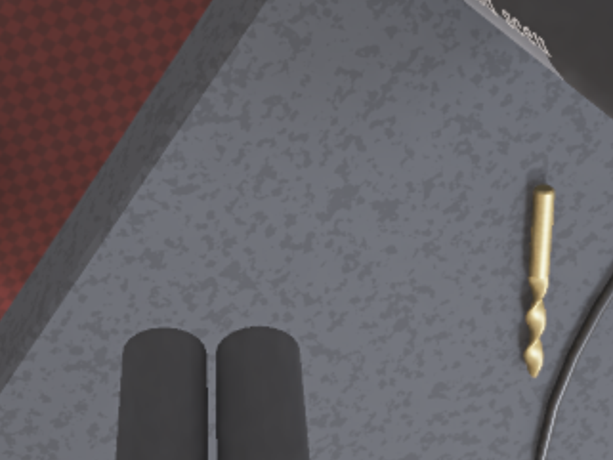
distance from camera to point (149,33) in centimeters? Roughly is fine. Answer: 115
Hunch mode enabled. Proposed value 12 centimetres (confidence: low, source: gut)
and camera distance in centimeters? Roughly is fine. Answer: 115
